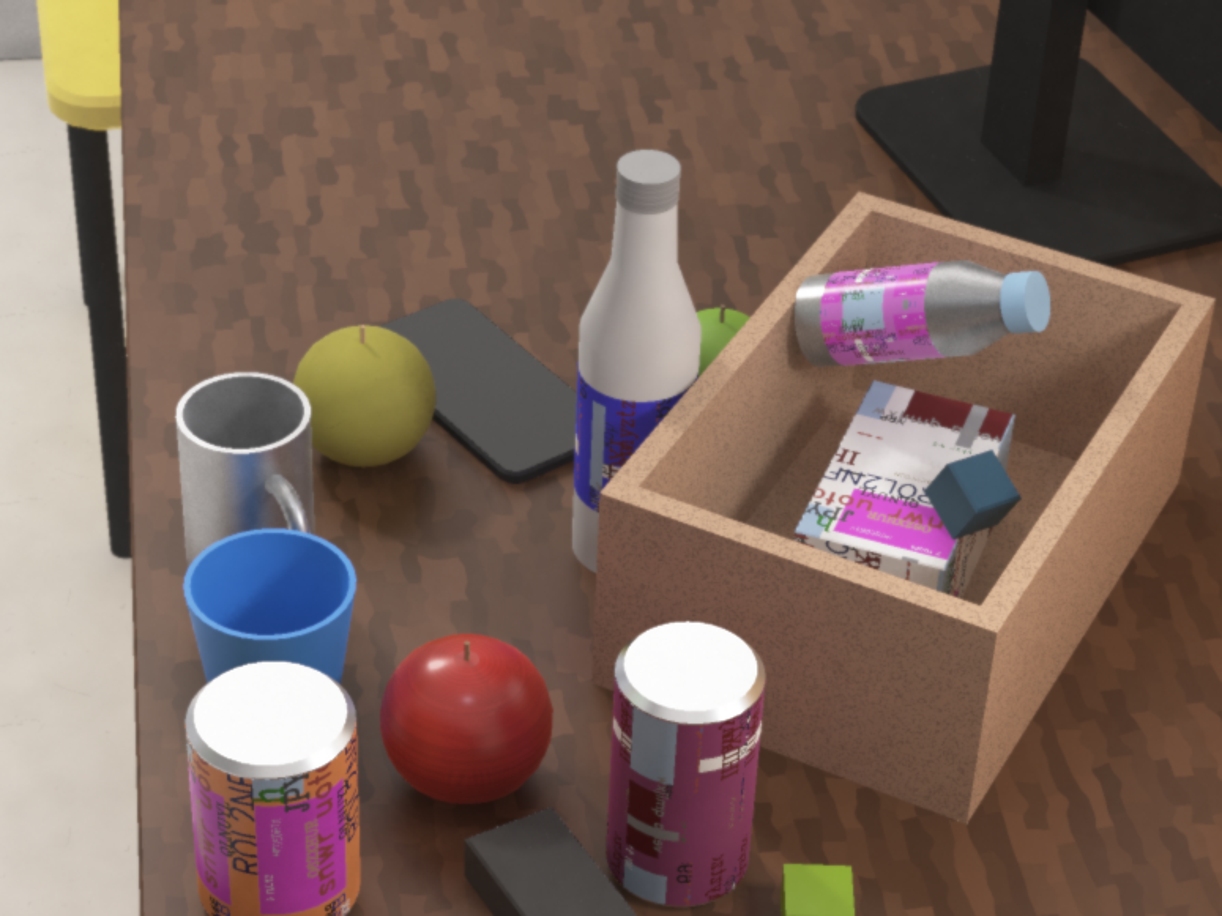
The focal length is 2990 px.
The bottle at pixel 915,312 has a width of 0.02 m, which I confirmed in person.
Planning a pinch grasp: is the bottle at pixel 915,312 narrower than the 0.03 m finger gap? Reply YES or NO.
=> YES.
